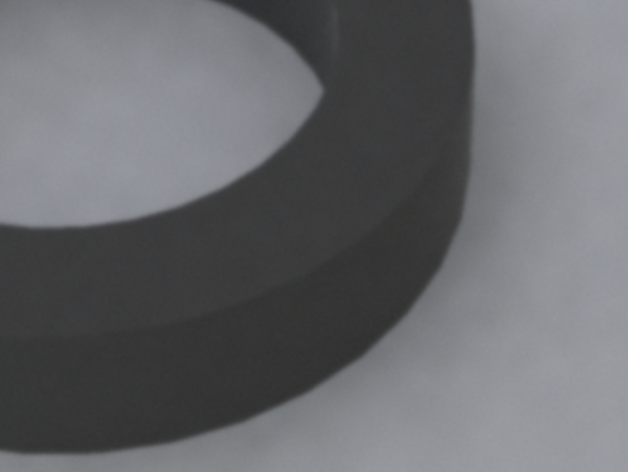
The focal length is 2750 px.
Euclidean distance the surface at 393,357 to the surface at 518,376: 0.017m
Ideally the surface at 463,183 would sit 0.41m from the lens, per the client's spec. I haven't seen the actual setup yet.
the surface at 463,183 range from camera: 0.392m
